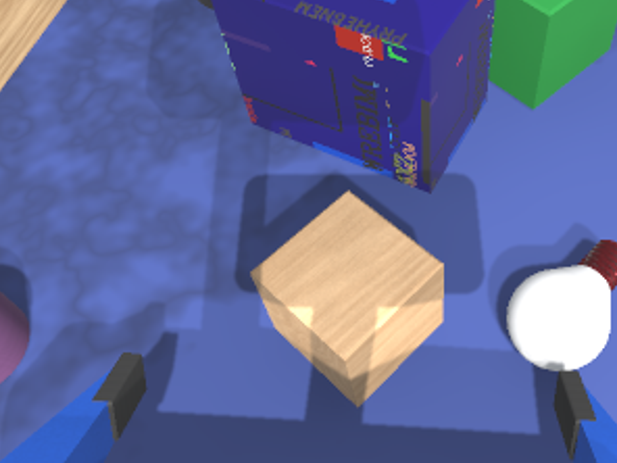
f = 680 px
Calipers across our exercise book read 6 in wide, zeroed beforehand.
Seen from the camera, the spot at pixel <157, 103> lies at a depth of 10.4 in.
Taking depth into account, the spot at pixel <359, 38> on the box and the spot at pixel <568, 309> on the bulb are 3.6 in apart.
